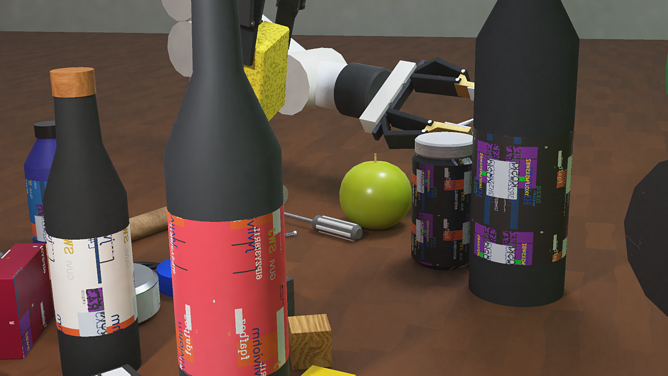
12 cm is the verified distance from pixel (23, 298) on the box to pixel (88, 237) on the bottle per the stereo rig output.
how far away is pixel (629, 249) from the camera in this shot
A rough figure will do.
~44 cm
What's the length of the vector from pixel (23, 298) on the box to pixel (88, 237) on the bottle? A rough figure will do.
12 cm
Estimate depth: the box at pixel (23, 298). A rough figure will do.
~68 cm
